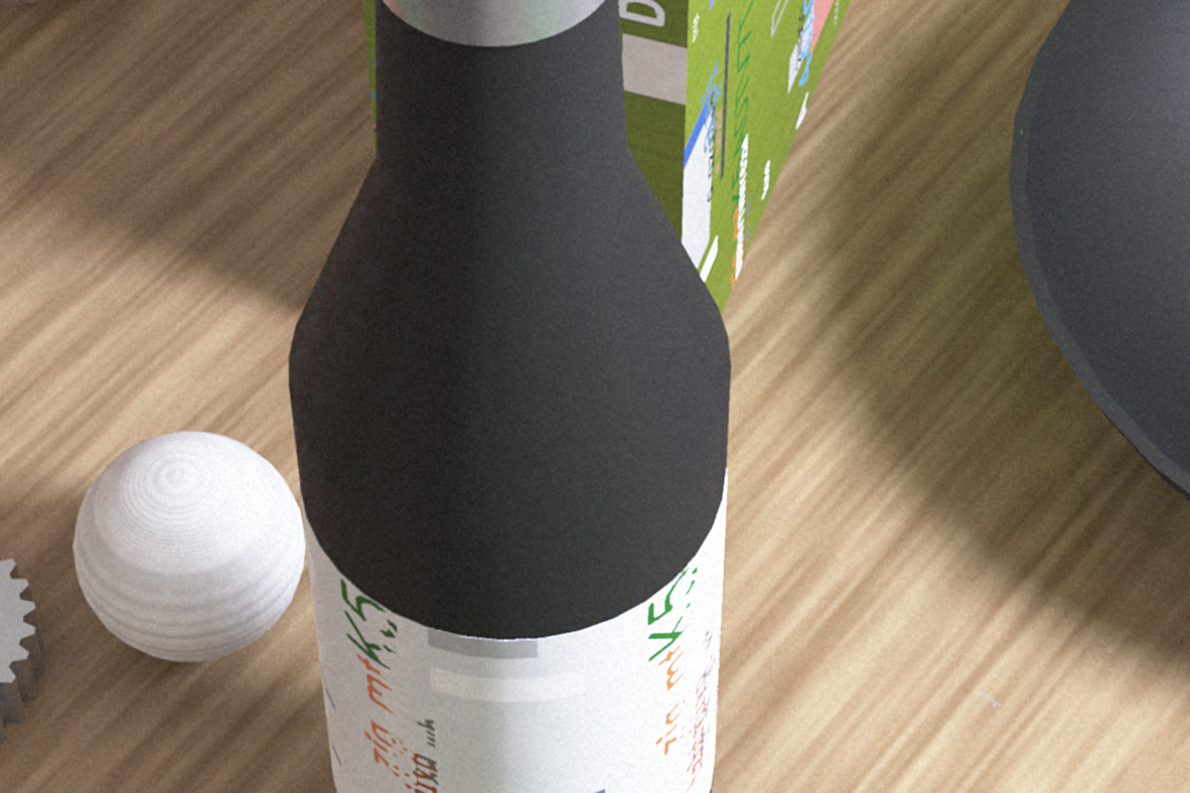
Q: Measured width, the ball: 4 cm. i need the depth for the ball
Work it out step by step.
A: Physical size ≈ 4.0 cm (your figure)
Edge pixels: (96, 479), (281, 613)
Size in pixels = √((281 − 96)² + (613 − 479)²) = 228 px
Focal length ≈ 3420 px
Depth = focal length × physical size / size in pixels = 3420 × 4.0 / 228 = 60.0 cm
